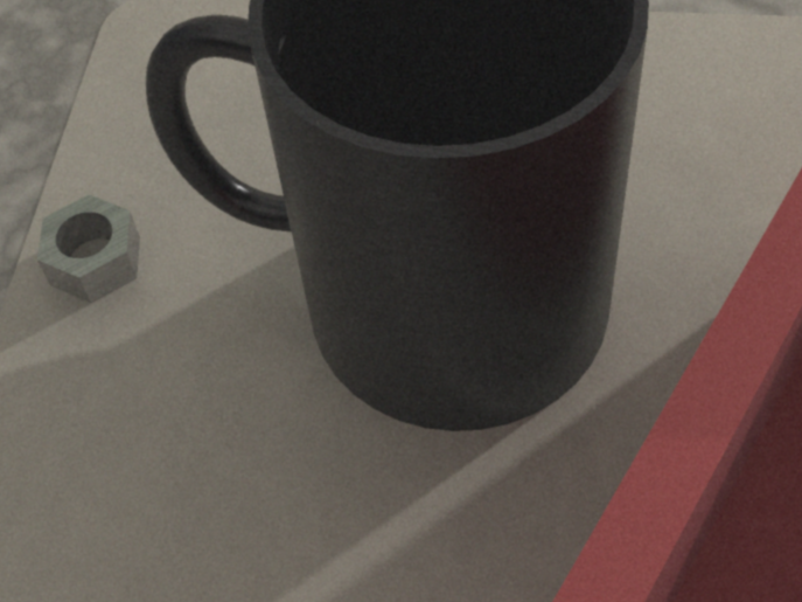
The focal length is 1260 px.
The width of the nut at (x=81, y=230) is 29 millimetres.
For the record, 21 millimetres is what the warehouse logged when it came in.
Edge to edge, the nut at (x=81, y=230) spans 21 millimetres.
